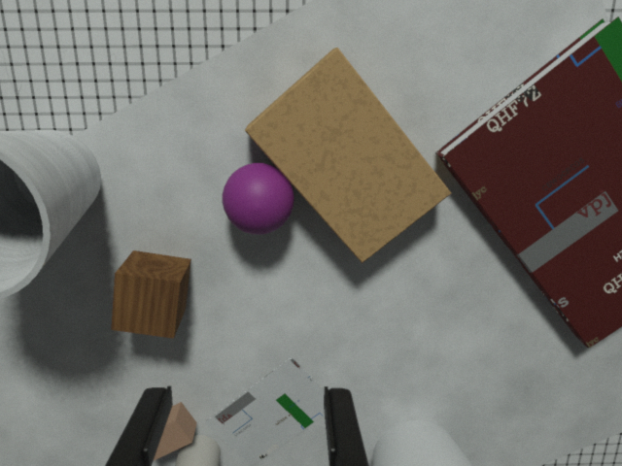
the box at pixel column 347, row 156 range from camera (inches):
11
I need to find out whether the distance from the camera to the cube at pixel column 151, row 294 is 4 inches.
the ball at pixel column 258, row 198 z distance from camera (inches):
11
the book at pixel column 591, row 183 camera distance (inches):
12
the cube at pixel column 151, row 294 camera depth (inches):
12
